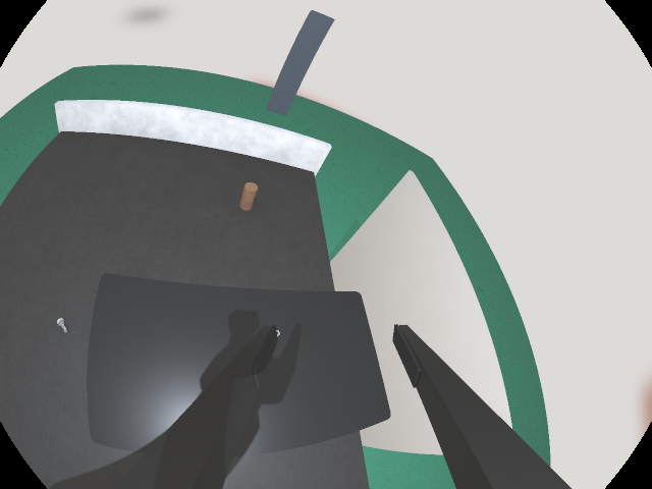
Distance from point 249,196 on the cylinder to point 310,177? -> around 258 millimetres
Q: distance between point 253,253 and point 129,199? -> around 303 millimetres
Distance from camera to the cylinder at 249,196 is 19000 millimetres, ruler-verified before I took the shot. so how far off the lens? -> It looks closer to 454 millimetres, so I'd double-check that 19000 millimetres.
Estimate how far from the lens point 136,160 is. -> around 409 millimetres
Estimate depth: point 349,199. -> around 2322 millimetres
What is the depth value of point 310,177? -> around 665 millimetres
